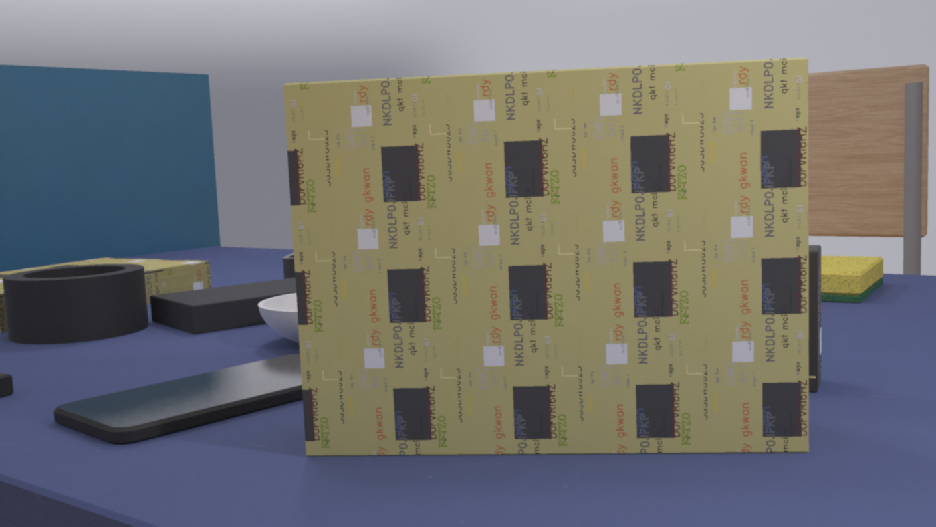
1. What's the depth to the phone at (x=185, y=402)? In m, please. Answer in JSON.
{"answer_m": 0.494}
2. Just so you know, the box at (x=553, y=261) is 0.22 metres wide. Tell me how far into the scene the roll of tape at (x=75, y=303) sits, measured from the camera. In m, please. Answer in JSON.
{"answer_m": 0.751}
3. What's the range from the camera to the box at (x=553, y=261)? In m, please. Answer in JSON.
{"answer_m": 0.417}
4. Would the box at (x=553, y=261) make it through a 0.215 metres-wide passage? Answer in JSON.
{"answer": false}
